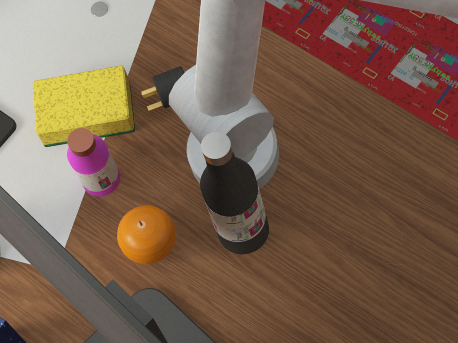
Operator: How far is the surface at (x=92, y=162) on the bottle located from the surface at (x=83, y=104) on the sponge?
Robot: about 11 centimetres
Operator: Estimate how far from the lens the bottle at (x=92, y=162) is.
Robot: about 150 centimetres
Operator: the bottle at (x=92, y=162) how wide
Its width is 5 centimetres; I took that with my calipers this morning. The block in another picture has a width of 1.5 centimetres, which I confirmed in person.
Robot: 5 centimetres
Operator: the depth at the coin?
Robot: about 182 centimetres
